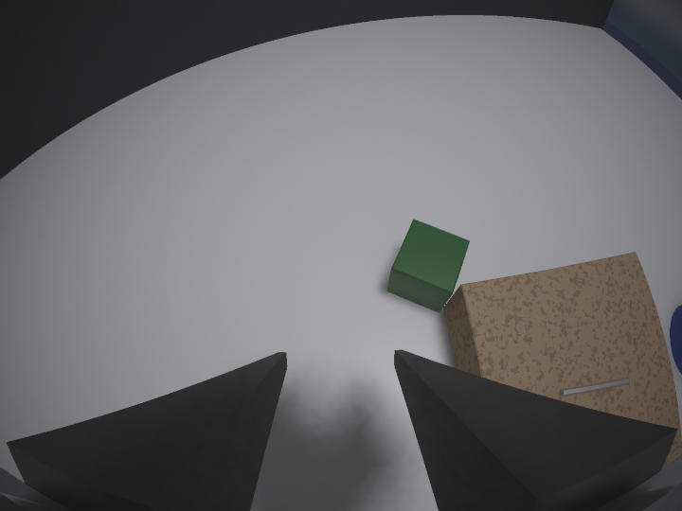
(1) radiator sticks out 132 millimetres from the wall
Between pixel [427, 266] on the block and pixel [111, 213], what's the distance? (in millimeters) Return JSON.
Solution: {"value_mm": 326}
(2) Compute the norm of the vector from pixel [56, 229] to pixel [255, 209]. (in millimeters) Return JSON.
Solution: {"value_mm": 282}
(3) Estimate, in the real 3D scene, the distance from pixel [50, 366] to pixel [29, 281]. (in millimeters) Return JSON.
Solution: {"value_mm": 128}
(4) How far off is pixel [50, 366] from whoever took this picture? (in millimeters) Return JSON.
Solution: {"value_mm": 214}
